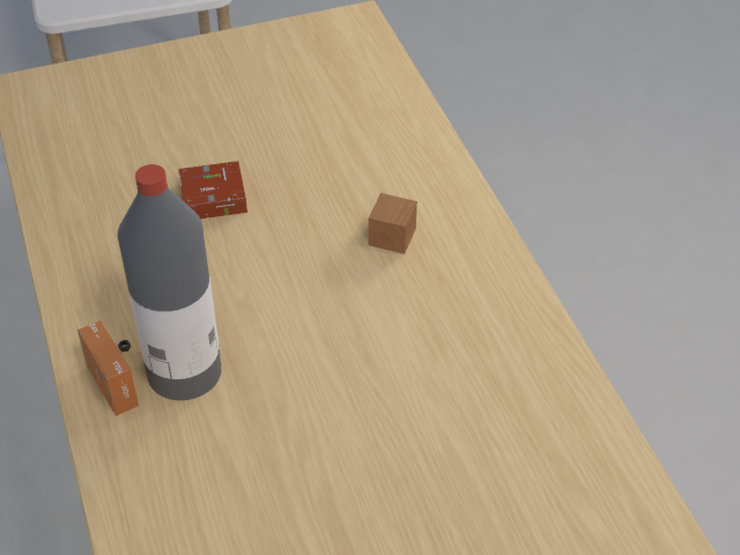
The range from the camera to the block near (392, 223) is 152 cm.
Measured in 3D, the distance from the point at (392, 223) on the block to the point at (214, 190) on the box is 25 cm.
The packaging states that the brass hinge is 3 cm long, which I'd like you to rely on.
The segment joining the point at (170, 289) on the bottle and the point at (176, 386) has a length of 16 cm.
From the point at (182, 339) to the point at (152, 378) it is 10 cm.
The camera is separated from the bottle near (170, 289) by 126 cm.
